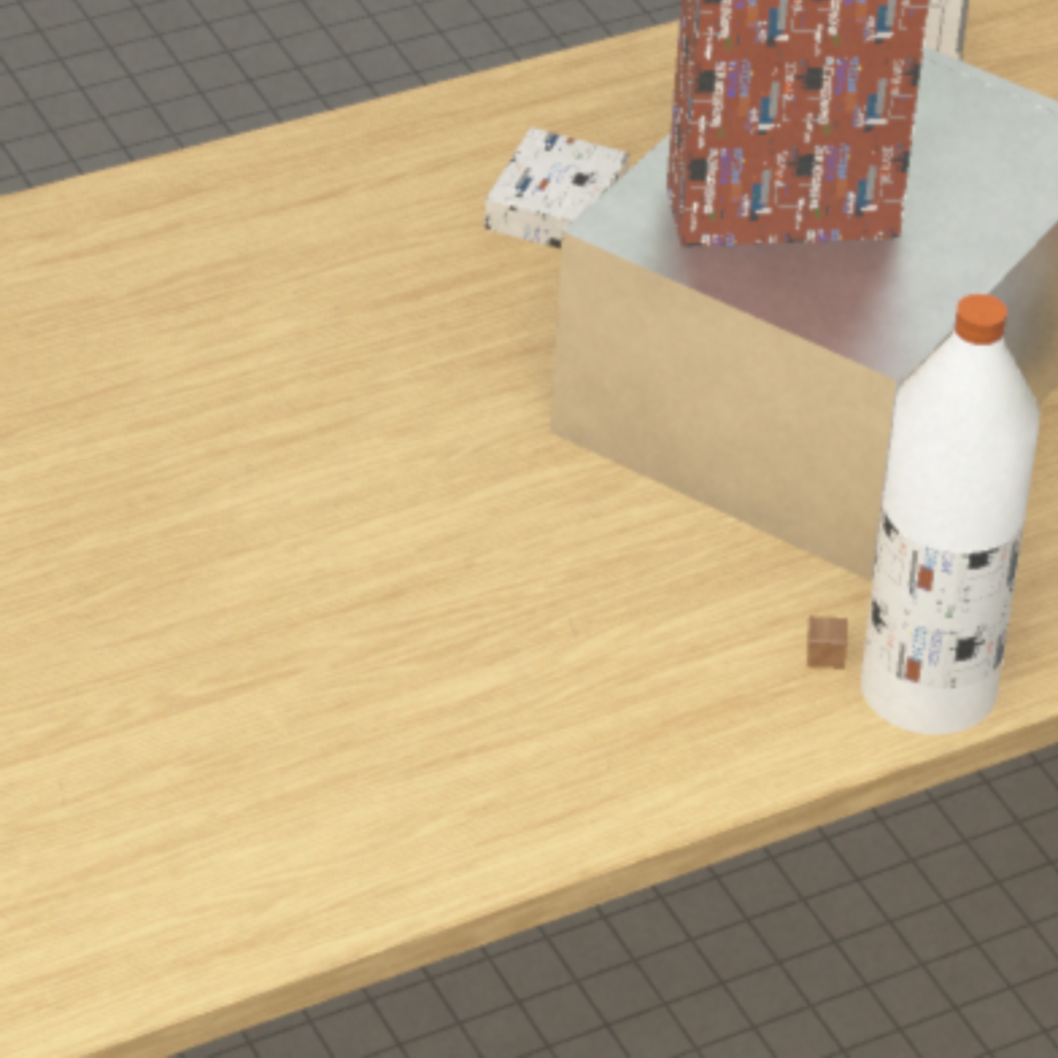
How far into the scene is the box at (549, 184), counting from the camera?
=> Around 3.24 m.
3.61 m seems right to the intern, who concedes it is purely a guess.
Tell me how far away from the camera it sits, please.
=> Around 3.24 m.
